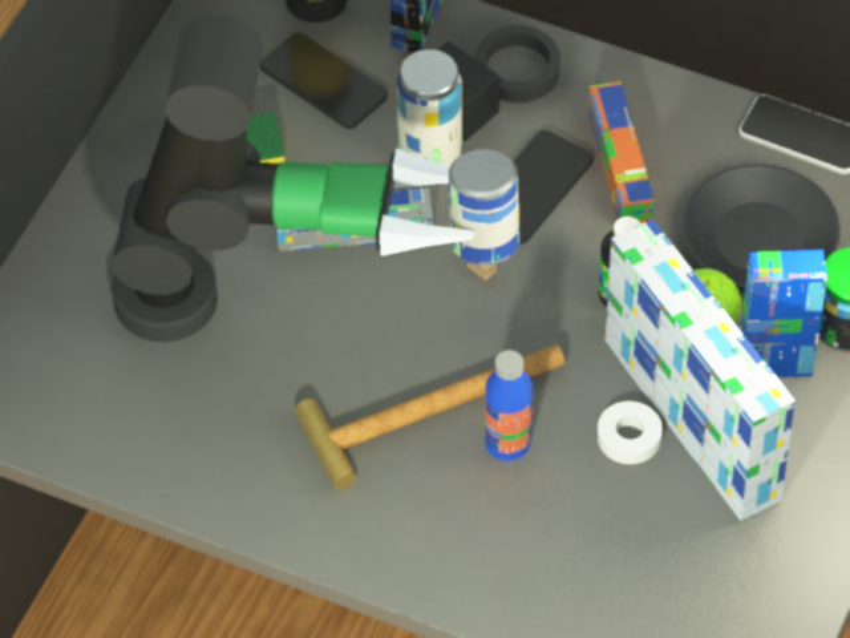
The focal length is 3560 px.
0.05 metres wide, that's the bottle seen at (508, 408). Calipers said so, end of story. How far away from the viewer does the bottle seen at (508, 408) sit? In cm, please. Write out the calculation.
Real span ≈ 5.0 cm (as stated)
Edge pixels: (485, 406), (530, 406)
Span in pixels = 530 − 485 = 45 px
Distance from the camera = focal length × real span ÷ span in pixels = 3560 × 5.0 ÷ 45 = 395.6 cm
